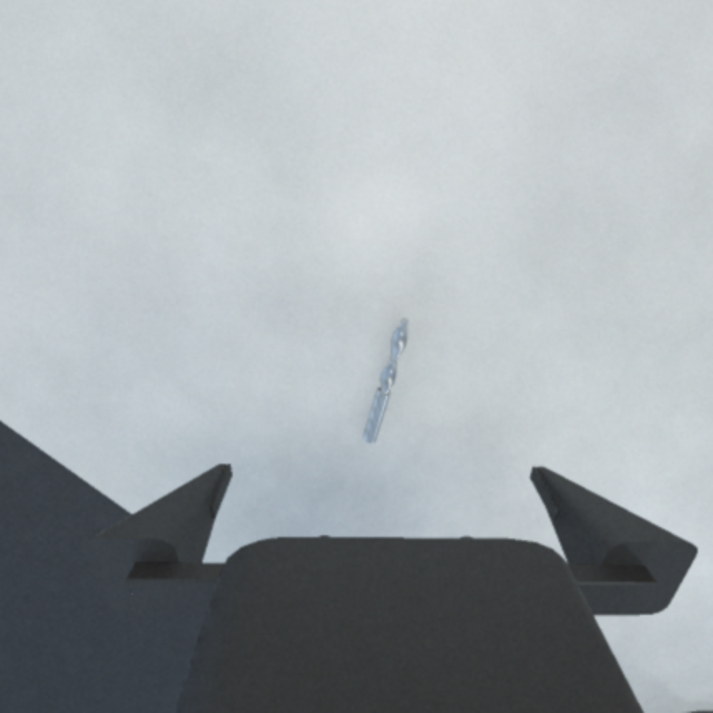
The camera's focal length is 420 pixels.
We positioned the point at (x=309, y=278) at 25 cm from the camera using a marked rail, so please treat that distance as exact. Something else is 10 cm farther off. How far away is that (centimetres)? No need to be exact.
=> Going by the figure you gave, it's 35 cm.
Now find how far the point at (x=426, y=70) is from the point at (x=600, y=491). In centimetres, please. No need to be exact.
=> I get 30 cm.
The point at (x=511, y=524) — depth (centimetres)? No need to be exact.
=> It's 32 cm away.
